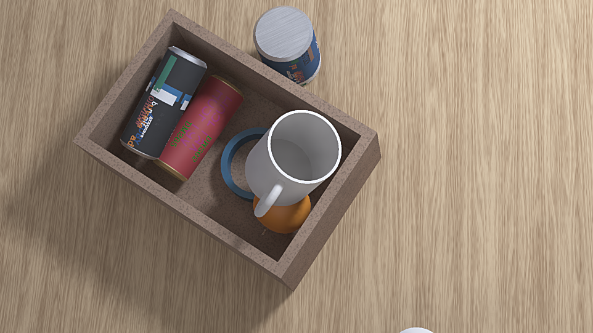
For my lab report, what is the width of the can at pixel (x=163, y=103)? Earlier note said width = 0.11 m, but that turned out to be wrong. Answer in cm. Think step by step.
Depth ≈ 125.3 cm
Endpoints: (143, 93), (182, 114)
Span in pixels = √((182 - 143)² + (114 - 93)²) = 44 px
Focal length ≈ 1040 px
Actual span = depth × span in pixels / focal length = 125.3 × 44 / 1040 = 5.3 cm
